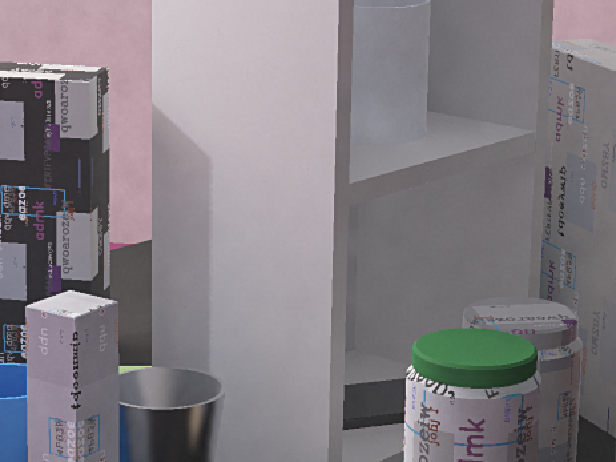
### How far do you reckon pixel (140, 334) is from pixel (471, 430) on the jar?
56 cm

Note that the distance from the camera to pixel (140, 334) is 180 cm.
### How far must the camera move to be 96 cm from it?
84 cm

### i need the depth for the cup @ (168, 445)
137 cm

